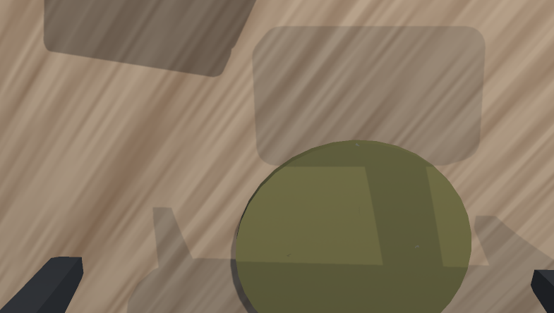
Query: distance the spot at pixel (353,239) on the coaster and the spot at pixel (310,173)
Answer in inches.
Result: ~1.3 in
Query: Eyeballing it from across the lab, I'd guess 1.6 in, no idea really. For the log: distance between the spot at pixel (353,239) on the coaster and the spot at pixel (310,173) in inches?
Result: ~1.3 in
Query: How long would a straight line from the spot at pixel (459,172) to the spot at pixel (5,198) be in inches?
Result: ~6.8 in
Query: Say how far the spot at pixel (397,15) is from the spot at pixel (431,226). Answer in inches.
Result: ~3.1 in
